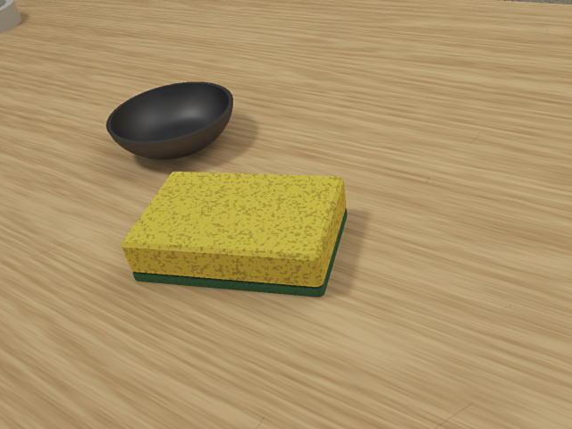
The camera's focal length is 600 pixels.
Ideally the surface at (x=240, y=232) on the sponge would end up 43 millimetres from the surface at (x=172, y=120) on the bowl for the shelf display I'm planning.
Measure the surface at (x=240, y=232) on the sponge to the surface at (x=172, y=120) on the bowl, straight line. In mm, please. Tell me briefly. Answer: roughly 188 millimetres
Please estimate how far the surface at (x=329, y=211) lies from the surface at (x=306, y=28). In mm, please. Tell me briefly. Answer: Around 339 millimetres, point to point.
